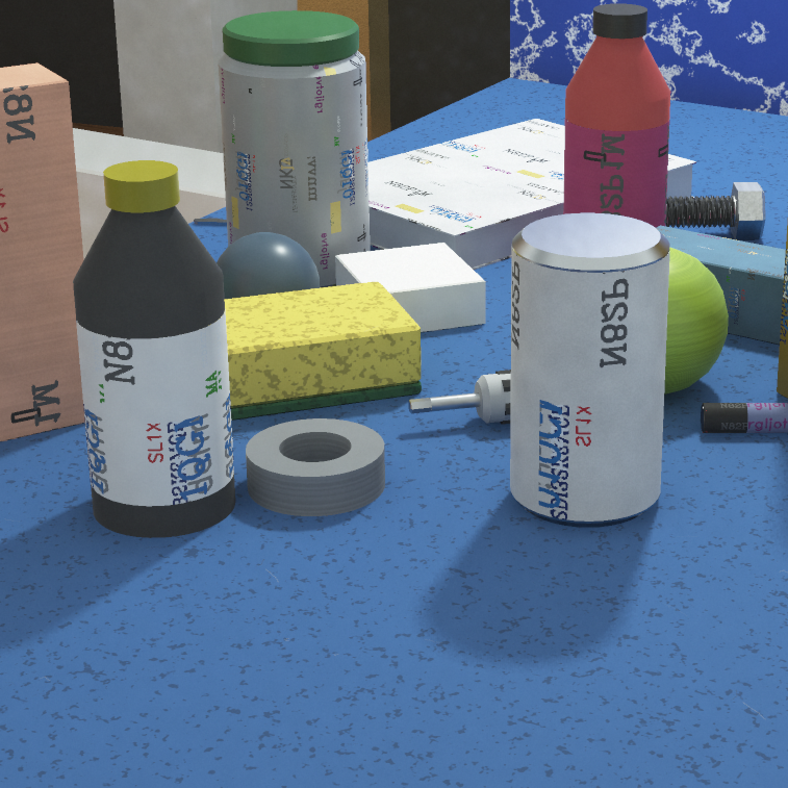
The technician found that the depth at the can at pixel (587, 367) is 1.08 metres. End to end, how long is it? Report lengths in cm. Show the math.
Distance from the camera ≈ 108.0 cm (your figure)
Edges: (589, 527), (590, 213)
Size in the image = √((590 − 589)² + (527 − 213)²) = 314 px
Focal length ≈ 1950 px
Real size = distance from the camera × size in the image ÷ focal length = 108.0 × 314 ÷ 1950 = 17.4 cm
